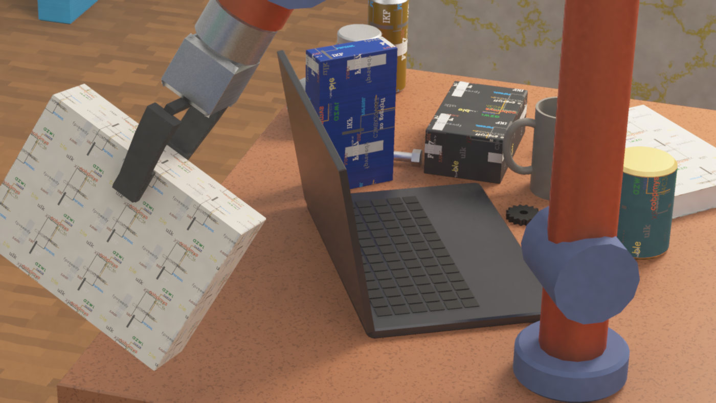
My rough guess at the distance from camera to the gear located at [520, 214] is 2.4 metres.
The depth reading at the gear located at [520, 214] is 2.2 metres.
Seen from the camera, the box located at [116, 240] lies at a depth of 1.7 metres.
